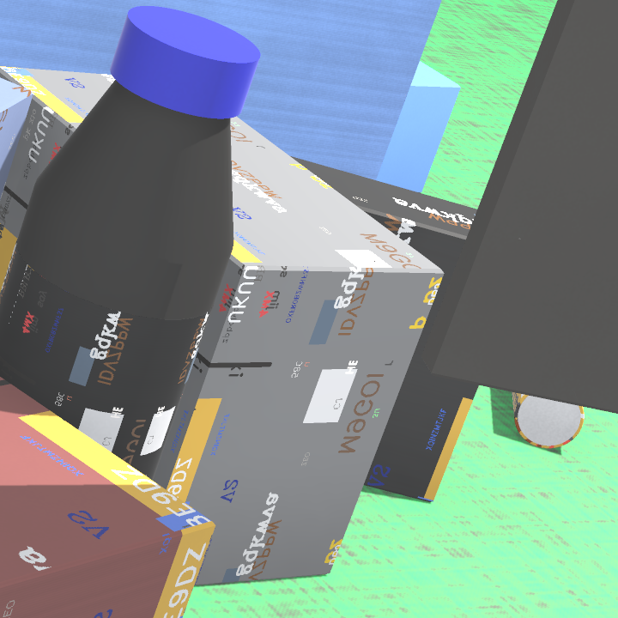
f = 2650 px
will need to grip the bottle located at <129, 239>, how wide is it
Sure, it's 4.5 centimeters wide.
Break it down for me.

Actual span ~ 4.5 cm, as given
No estimate is needed, so the answer is 4.5 cm.
